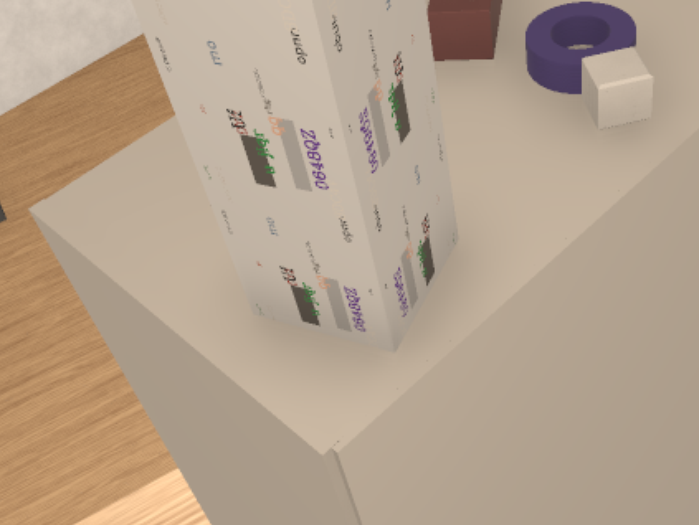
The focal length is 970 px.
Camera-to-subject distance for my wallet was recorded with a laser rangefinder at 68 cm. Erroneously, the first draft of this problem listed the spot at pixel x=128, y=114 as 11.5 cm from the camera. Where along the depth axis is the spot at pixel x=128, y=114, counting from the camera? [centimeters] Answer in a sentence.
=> The camera sees the spot at pixel x=128, y=114 at a depth of 317.7 cm.
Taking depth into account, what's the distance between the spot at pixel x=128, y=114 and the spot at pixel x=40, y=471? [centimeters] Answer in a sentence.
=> The straight-line distance between the spot at pixel x=128, y=114 and the spot at pixel x=40, y=471 is 133.7 cm.
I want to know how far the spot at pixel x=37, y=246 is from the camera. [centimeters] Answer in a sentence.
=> Relative to the camera, the spot at pixel x=37, y=246 sits at a depth of 279.6 cm.
